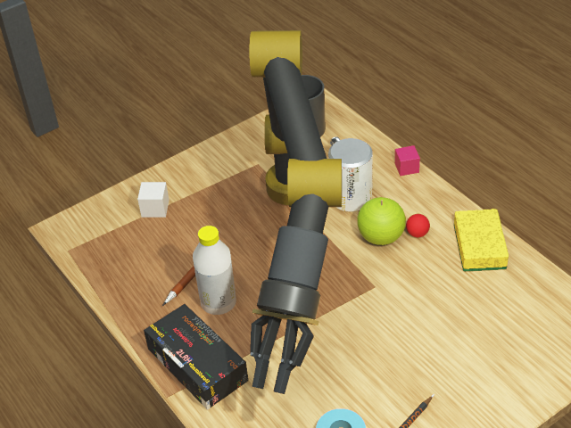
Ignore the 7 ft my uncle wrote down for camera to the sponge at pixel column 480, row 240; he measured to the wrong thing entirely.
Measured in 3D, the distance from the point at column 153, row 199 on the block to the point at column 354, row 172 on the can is 1.1 ft.
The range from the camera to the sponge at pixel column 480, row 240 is 5.4 ft.
